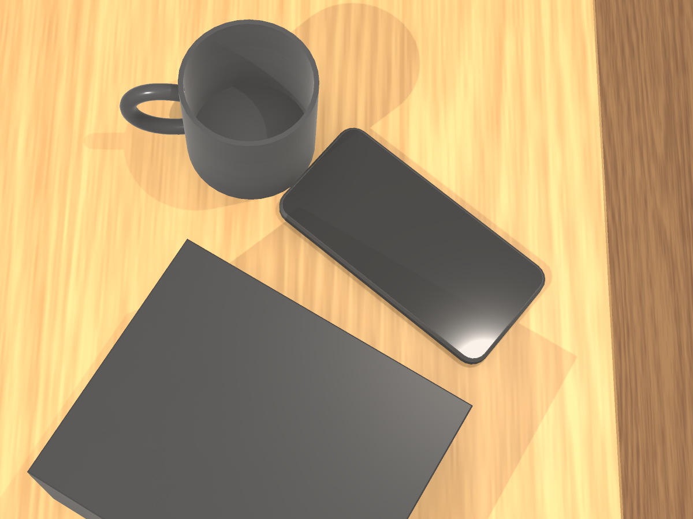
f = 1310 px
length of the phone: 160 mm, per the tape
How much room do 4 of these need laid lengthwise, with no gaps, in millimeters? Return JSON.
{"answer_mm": 640}
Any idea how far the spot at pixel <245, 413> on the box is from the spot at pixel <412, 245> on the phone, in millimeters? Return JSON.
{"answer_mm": 177}
